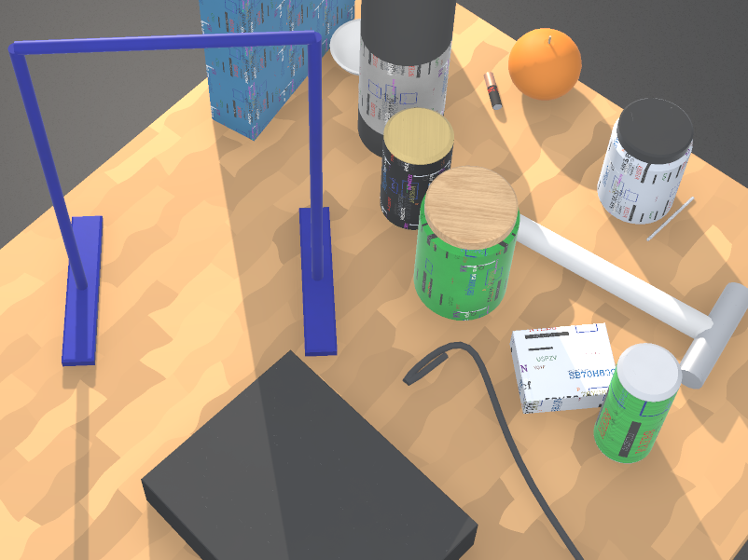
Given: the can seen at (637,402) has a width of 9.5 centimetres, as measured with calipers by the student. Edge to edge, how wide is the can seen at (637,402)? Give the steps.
True size ≈ 9.5 cm (given)
No estimate is needed, so the answer is 9.5 cm.
